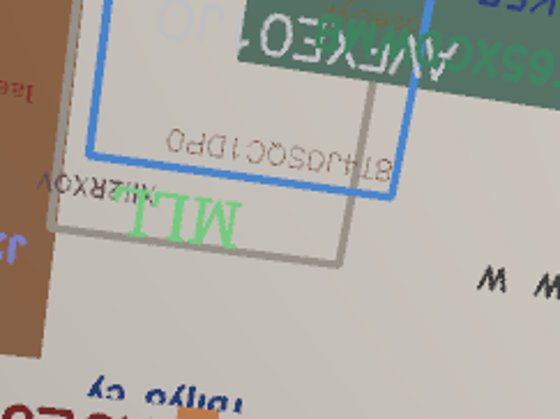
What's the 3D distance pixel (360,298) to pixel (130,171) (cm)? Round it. ~5 centimetres
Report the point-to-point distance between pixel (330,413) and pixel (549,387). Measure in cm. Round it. ~4 centimetres
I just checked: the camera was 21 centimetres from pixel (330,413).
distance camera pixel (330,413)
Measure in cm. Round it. 21 centimetres
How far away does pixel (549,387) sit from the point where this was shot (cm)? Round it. ~21 centimetres
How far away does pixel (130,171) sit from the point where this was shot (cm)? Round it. ~19 centimetres
